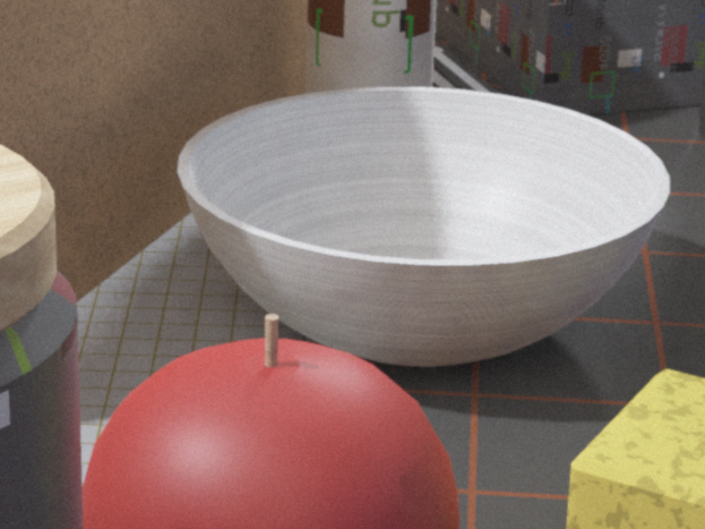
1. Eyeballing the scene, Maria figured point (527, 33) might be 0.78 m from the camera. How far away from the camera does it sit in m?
0.75 m
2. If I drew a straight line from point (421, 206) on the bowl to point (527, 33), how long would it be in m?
0.152 m
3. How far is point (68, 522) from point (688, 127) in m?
0.464 m
